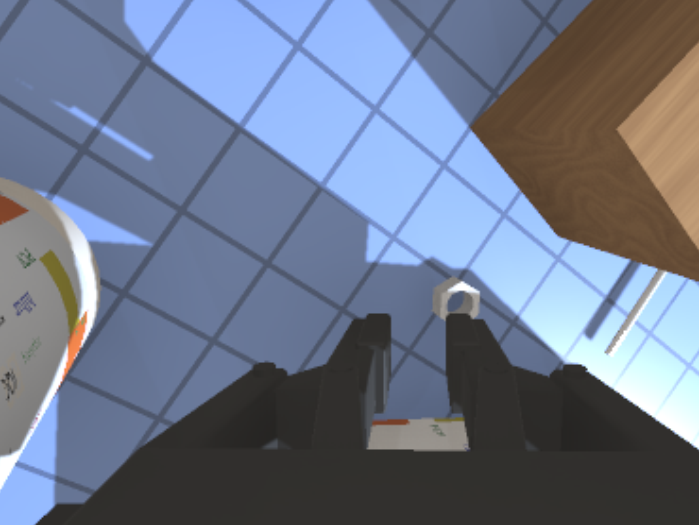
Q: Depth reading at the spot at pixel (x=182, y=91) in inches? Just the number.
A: 5.7
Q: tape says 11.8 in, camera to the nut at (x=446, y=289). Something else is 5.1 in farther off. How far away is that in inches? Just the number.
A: 16.9
